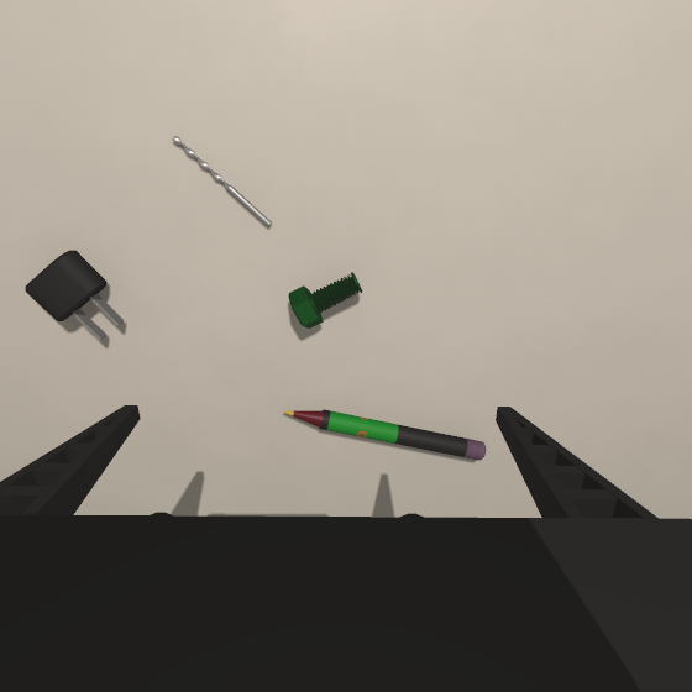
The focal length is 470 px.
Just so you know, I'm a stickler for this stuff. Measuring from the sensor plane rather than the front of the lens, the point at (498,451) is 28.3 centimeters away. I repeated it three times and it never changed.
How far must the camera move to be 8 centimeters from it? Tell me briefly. That comes to 20.3 centimeters.
